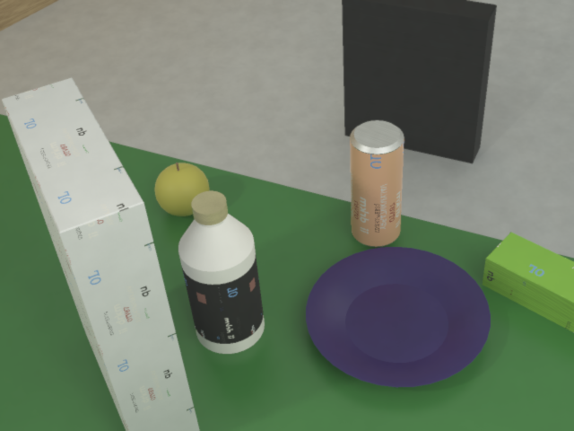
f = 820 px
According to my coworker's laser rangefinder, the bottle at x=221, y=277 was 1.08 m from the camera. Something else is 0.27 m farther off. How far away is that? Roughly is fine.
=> 1.35 m
